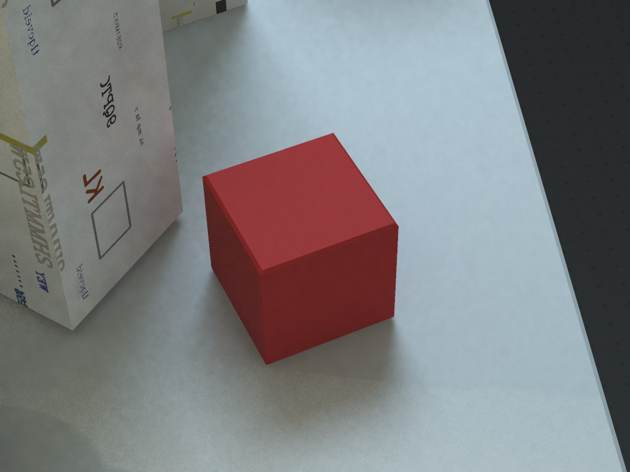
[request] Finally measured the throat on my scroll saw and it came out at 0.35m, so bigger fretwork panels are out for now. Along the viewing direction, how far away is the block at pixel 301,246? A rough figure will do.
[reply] The block at pixel 301,246 sits about 0.44m away.
